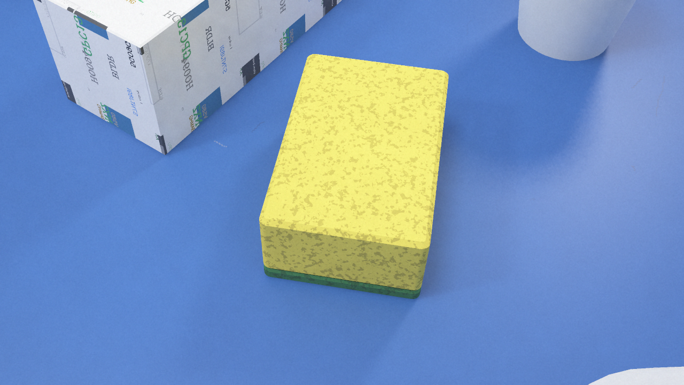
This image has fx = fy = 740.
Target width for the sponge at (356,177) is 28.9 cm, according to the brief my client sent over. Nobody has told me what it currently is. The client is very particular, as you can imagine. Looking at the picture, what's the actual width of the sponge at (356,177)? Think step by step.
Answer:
Depth ≈ 30.8 cm
Edge pixels: (276, 161), (436, 186)
Size in pixels = √((436 - 276)² + (186 - 161)²) = 162 px
Physical size = depth × size in pixels / focal length = 30.8 × 162 / 740 = 6.7 cm
